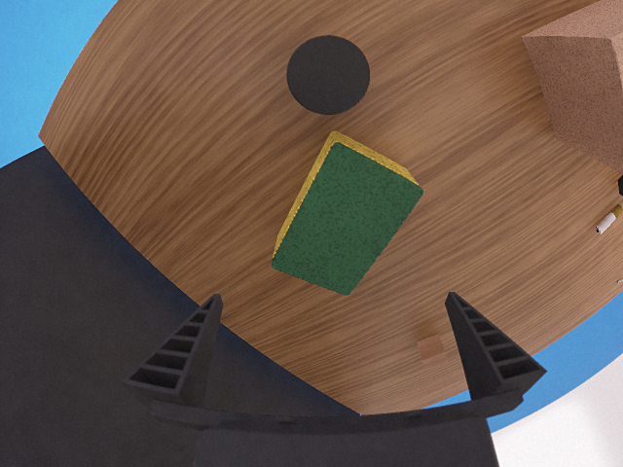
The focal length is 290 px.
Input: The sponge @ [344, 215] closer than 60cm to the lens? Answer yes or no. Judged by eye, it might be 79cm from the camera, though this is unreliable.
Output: Yes
